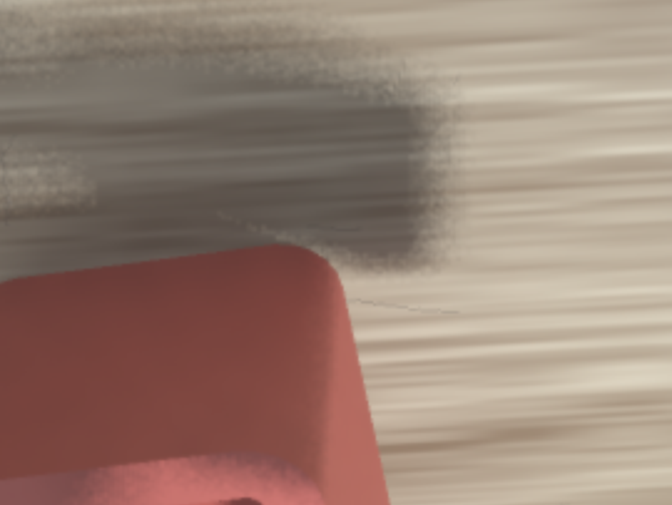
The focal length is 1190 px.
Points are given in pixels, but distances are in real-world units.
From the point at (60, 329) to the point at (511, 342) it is 2.8 inches.
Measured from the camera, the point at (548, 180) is 7 inches away.
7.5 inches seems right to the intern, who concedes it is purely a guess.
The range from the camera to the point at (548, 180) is 7 inches.
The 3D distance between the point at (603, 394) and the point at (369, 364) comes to 1.6 inches.
